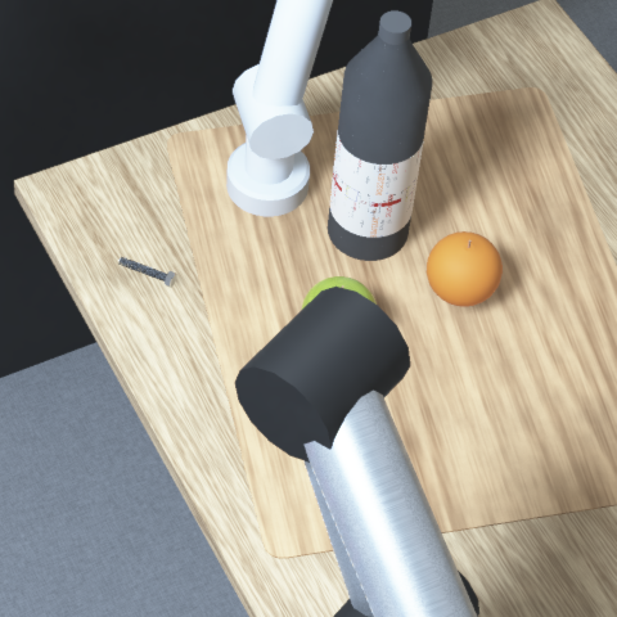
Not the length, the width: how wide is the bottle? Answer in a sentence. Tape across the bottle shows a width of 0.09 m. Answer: The bottle measures 0.09 m across.
